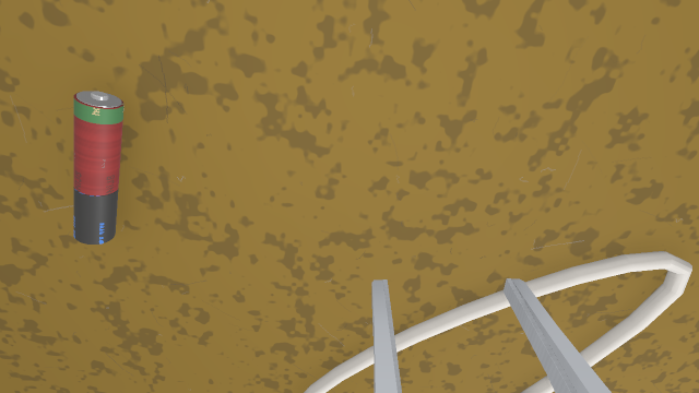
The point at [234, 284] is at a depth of 128 mm.
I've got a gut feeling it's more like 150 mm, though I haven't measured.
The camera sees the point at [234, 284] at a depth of 128 mm.
